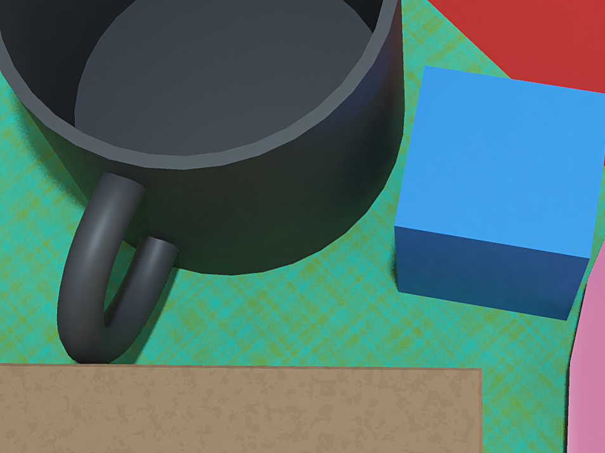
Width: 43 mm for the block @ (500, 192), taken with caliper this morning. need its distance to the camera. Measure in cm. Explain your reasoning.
Actual span = 4.3 cm (from the question)
Edges: (403, 178), (597, 209)
Apparent span = sqrt((597 - 403)^2 + (209 - 178)^2) = 196 px
Focal length: about 1430 px
Depth = focal length * actual span / apparent span = 1430 * 4.3 / 196 = 31.4 cm
